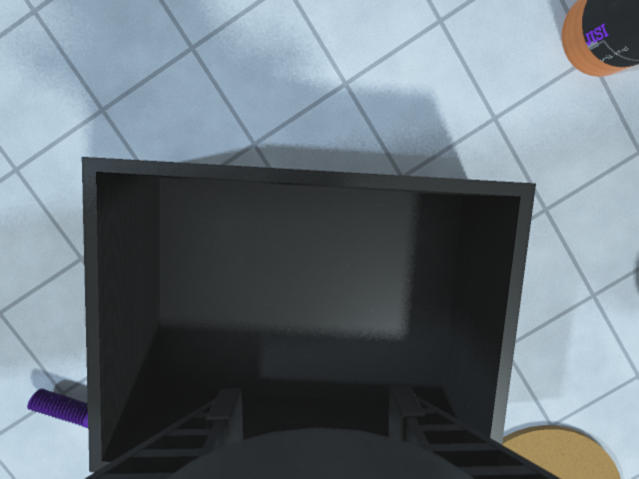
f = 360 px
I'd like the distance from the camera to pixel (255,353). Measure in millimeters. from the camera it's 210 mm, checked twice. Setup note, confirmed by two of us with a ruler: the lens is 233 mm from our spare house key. 210 mm
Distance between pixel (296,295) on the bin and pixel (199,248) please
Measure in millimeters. 60 mm
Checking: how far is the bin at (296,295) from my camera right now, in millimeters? 206 mm
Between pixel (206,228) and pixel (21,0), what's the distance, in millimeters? 149 mm
